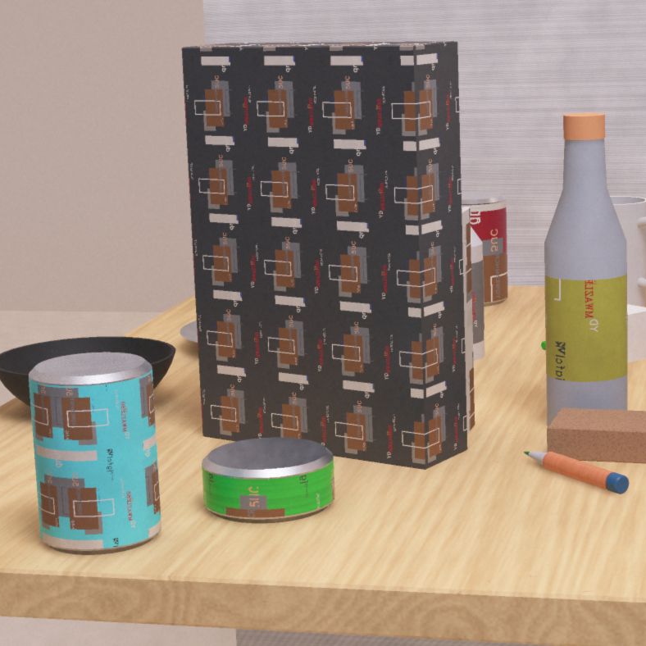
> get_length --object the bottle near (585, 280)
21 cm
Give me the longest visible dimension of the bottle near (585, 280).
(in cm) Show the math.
Physical size ≈ 21.0 cm (given)
So the length is 21.0 cm.
